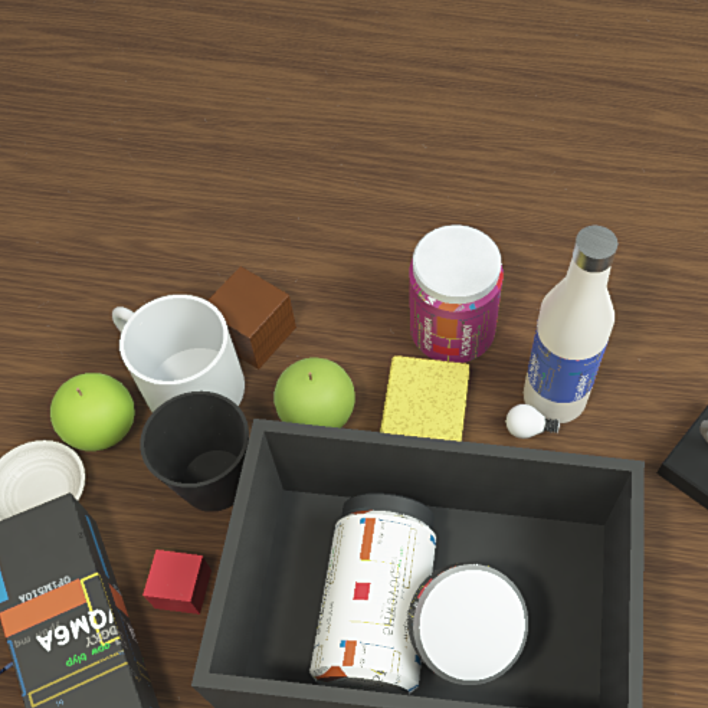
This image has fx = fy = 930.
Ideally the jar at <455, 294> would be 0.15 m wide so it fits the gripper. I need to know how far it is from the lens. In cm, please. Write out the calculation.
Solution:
Real size ~ 7.7 cm
Edge pixels: (410, 294), (500, 294)
Size in pixels = 500 - 410 = 90 px
Depth = focal length * real size / size in pixels = 930 * 7.7 / 90 = 79.6 cm
